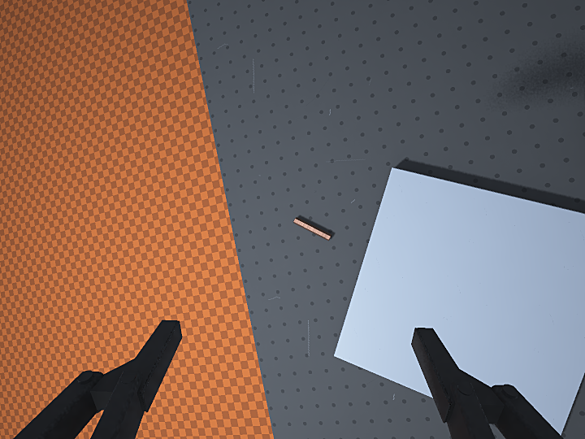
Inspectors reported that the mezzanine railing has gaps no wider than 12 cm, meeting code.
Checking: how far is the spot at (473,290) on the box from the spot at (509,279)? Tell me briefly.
3.6 cm or so.
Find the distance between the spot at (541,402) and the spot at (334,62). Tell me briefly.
Straight line: 44.7 cm.
